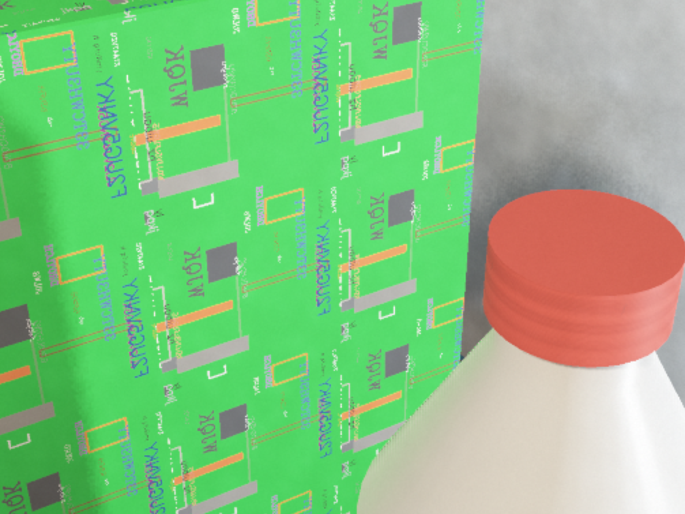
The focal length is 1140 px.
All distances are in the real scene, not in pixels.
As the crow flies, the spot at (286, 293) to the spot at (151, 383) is 4.5 cm.
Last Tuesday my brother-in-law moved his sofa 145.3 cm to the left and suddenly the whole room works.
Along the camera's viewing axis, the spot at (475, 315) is 112.6 cm out.
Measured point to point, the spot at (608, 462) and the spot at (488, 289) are 3.2 cm apart.
